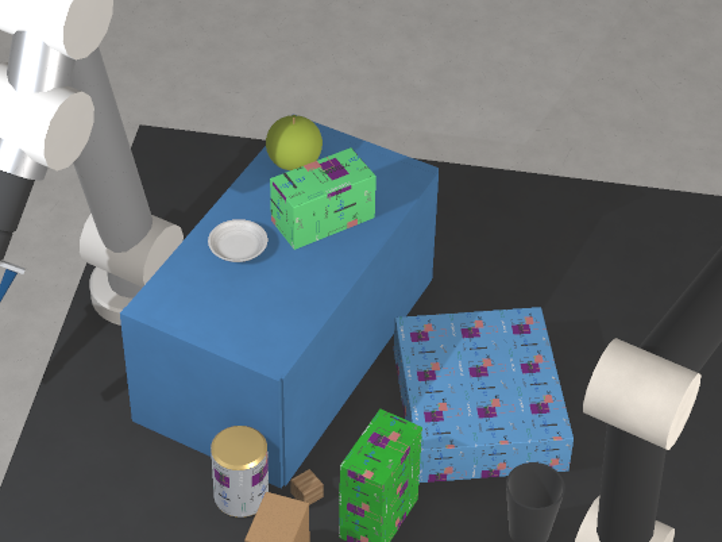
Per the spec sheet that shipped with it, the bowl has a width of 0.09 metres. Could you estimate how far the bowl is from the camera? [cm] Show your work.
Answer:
Physical size ≈ 9.0 cm (as stated)
Edge pixels: (208, 240), (266, 240)
Apparent size = 266 − 208 = 58 px
Focal length ≈ 1790 px
Distance = focal length × physical size ÷ apparent size = 1790 × 9.0 ÷ 58 = 277.8 cm
